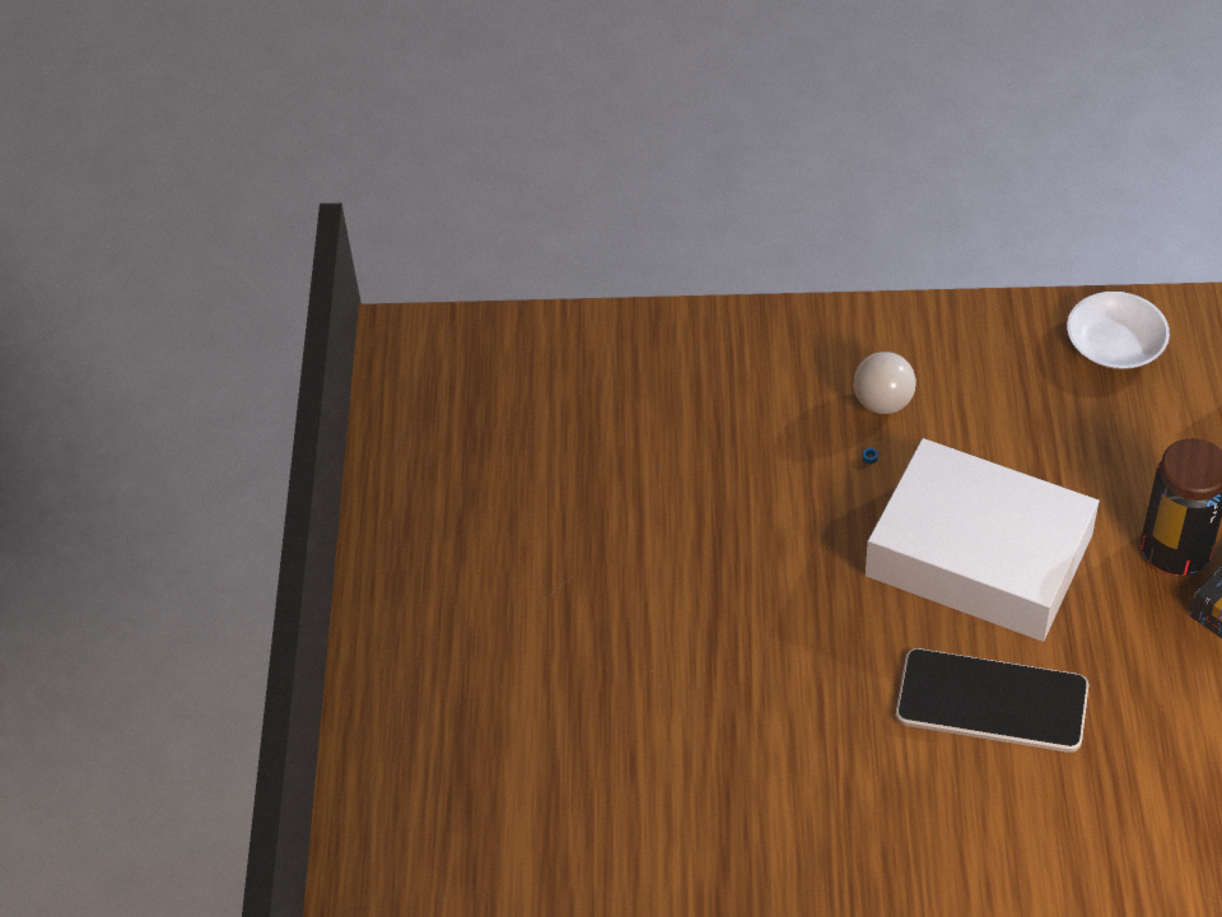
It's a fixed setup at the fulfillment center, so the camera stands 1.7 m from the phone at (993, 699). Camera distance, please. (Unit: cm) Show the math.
Depth ≈ 170.0 cm (as stated)
So the depth is 170.0 cm.
